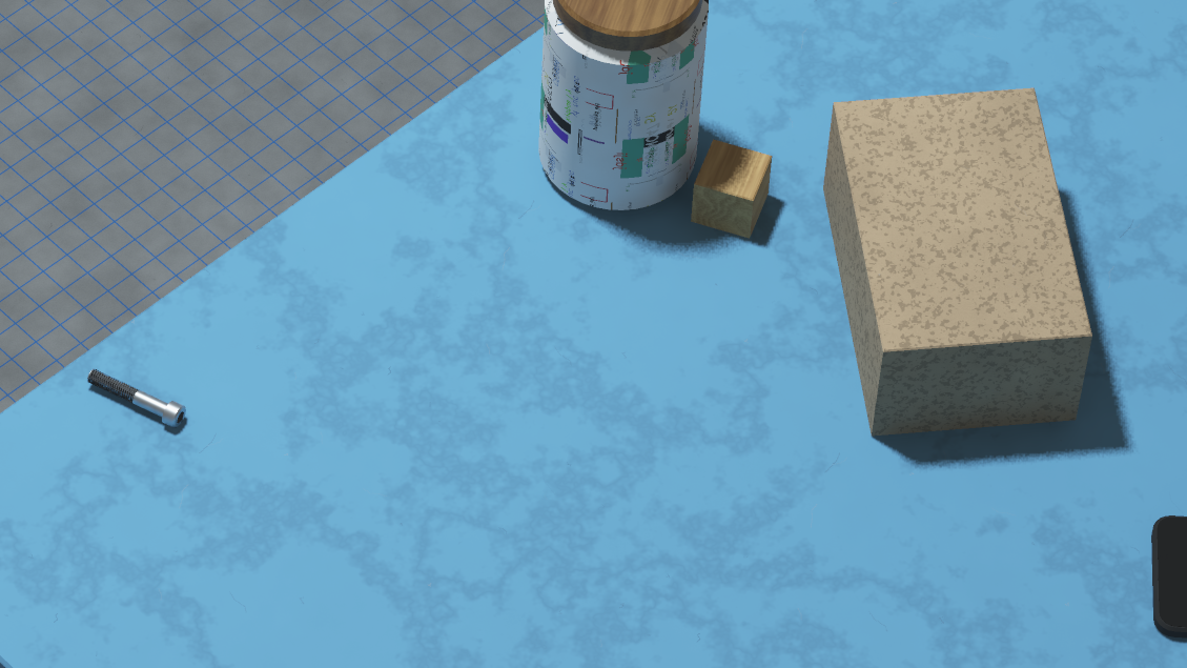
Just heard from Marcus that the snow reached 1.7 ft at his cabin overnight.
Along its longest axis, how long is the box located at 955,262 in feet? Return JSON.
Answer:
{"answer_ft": 0.6}
